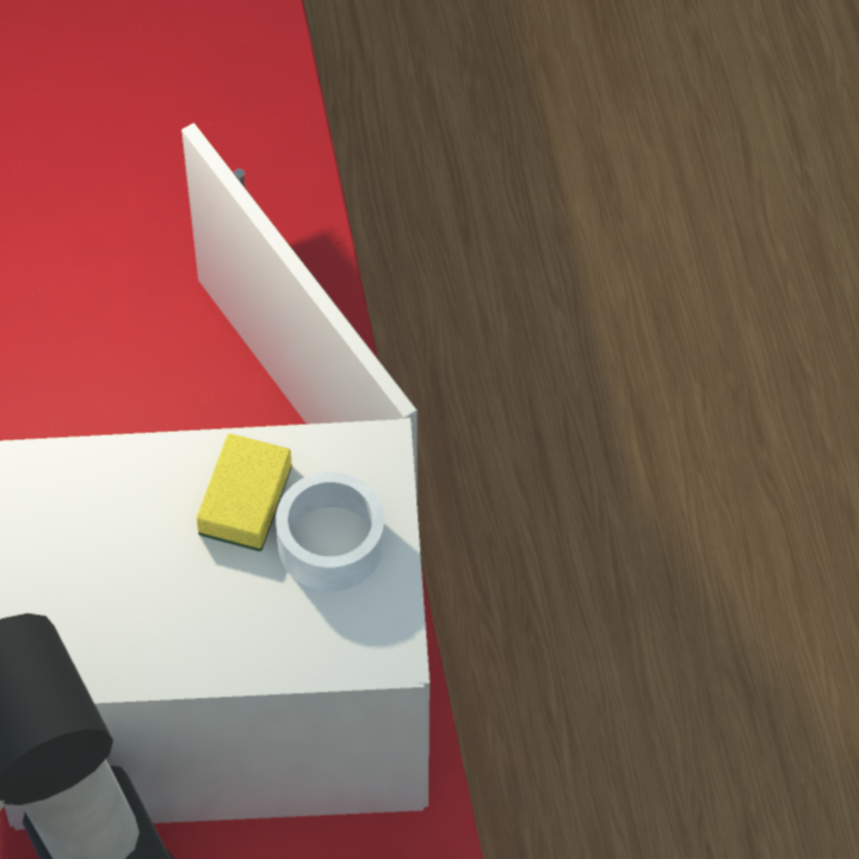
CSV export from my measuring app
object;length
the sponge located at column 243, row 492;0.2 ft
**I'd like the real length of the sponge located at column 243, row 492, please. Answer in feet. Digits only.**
0.2

